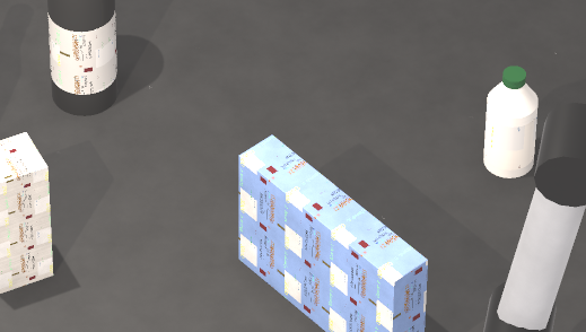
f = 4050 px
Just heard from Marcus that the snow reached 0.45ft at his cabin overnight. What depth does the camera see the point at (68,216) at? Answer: roughly 17.2ft
